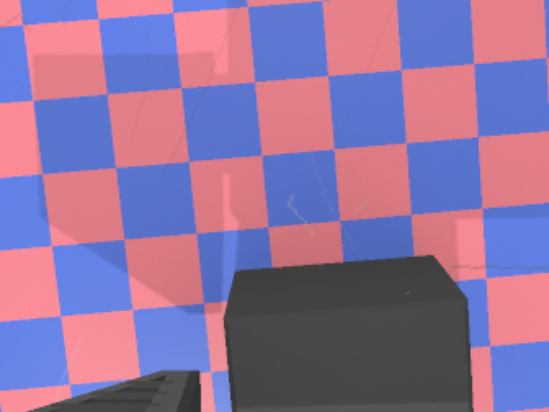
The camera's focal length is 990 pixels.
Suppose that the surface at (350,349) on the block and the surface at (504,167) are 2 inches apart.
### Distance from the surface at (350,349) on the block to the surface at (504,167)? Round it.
2 inches

